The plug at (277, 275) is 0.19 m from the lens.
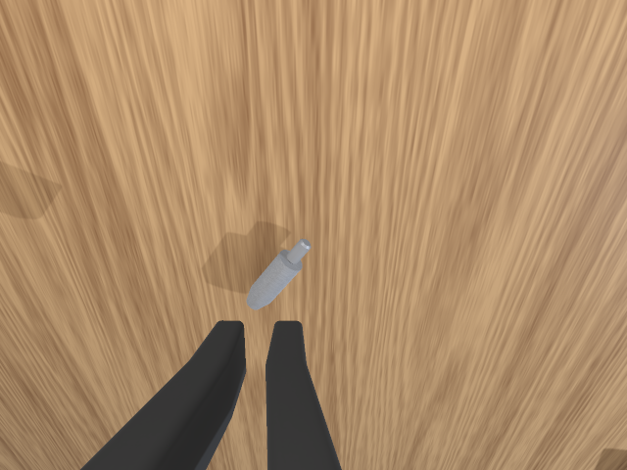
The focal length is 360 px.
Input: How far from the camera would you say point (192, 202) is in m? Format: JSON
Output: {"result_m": 0.19}
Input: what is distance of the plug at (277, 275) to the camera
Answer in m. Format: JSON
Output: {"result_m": 0.19}
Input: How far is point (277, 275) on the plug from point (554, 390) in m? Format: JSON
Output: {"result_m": 0.2}
